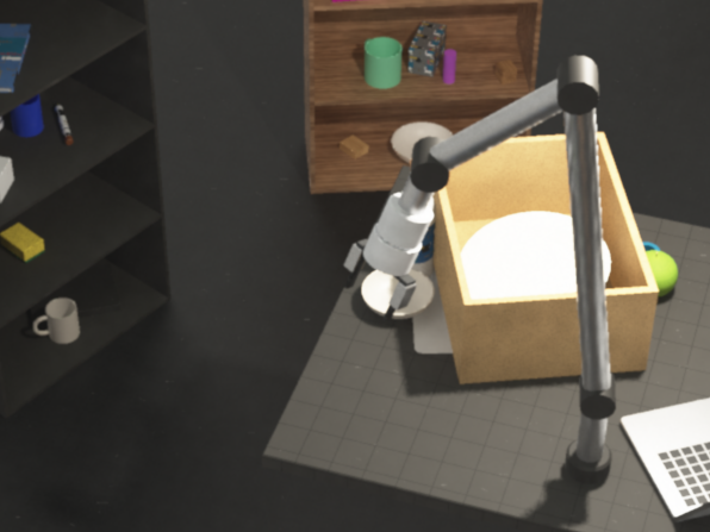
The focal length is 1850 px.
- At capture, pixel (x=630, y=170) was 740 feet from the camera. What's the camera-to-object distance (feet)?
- It looks closer to 15.7 feet, so I'd double-check that 740 feet.
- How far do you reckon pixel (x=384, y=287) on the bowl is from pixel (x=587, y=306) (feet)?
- About 2 feet.
